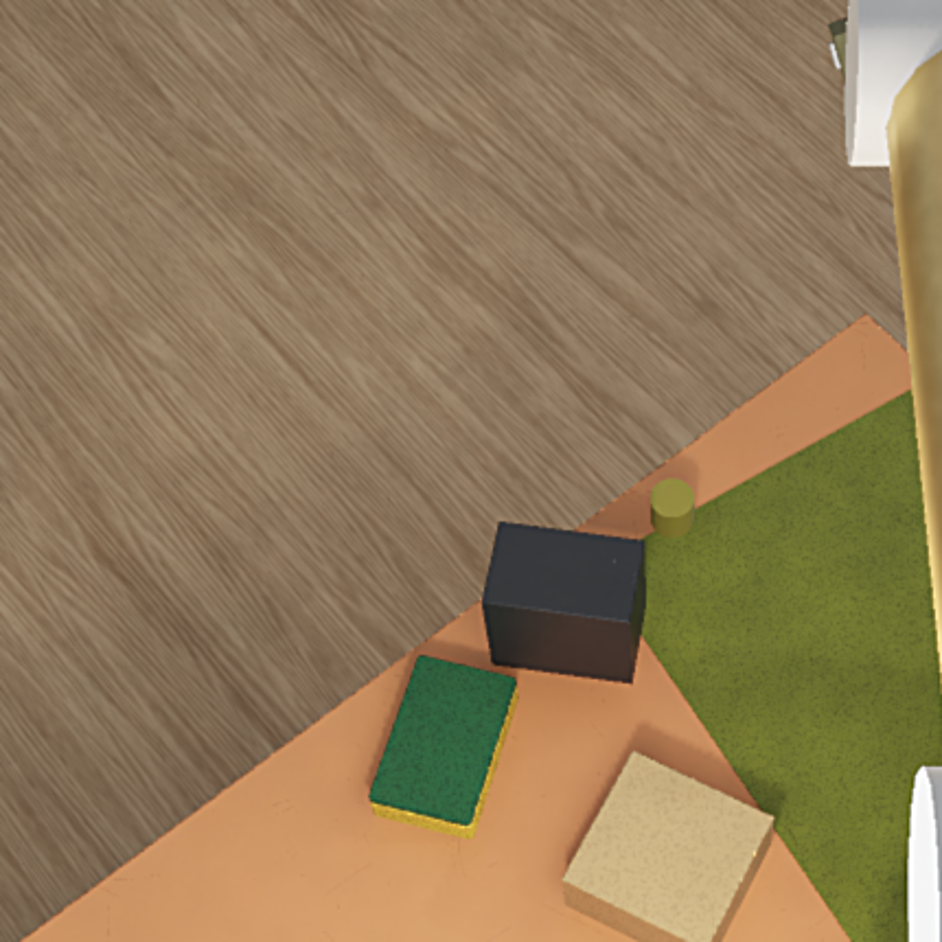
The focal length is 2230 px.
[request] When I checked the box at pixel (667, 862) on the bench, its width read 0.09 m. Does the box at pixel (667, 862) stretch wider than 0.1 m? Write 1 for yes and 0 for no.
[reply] 0
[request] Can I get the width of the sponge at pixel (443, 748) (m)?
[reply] 0.06 m
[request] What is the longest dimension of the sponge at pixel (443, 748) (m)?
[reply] 0.1 m
